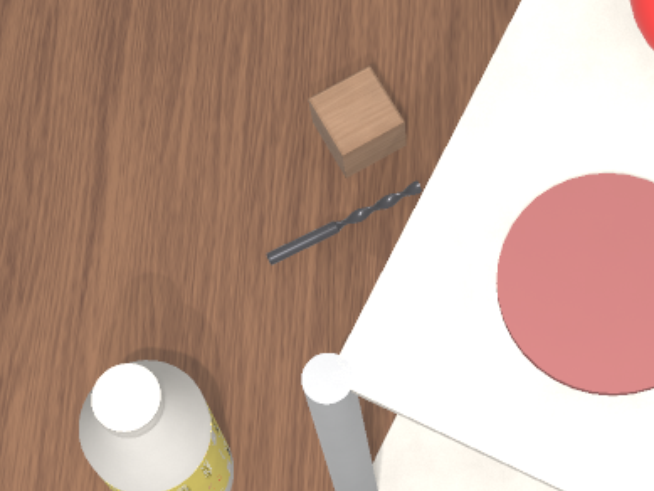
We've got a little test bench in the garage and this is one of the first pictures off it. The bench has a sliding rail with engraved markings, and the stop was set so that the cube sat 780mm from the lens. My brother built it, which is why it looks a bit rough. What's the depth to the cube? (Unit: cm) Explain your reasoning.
Distance = 78.0 cm, as given
There's nothing to calculate: the depth is 78.0 cm.
